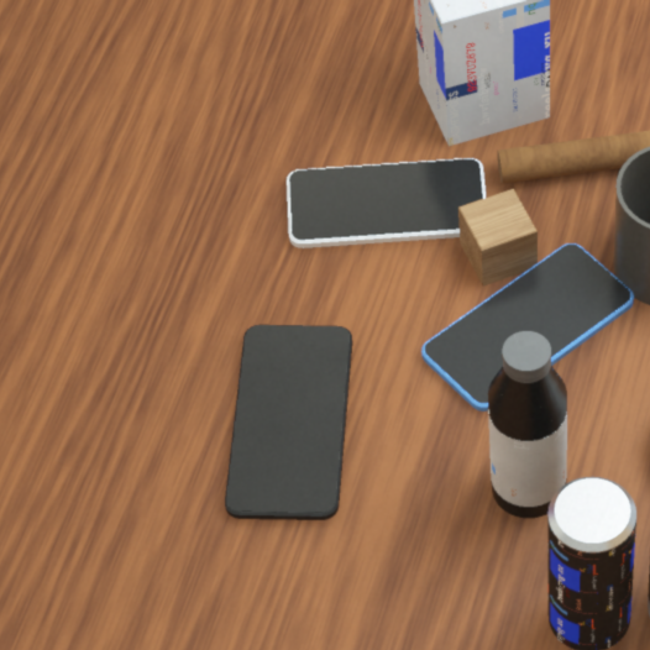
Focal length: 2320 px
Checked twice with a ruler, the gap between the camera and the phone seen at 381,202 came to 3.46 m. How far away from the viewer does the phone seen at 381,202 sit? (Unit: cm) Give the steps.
Distance from the camera ≈ 346.0 cm (from the question)
Answer: 346.0 cm
